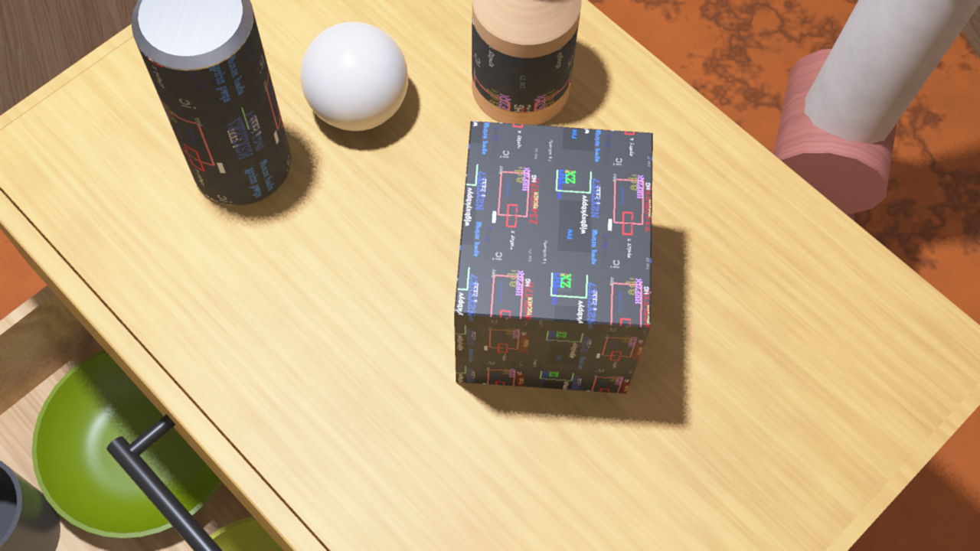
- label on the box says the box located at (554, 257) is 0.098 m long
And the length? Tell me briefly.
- 0.098 m.
